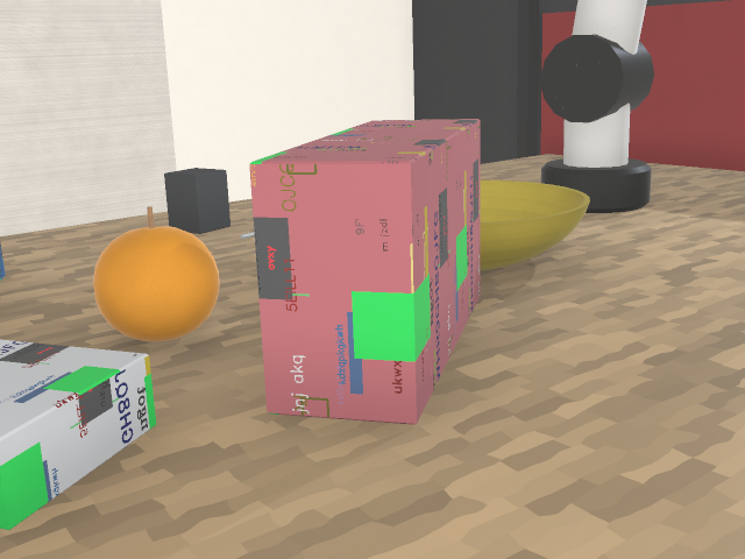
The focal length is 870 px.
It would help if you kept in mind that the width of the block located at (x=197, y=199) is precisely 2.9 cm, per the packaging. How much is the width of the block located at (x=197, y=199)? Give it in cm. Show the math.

Physical size = 2.9 cm (from the question)
No estimate is needed, so the answer is 2.9 cm.
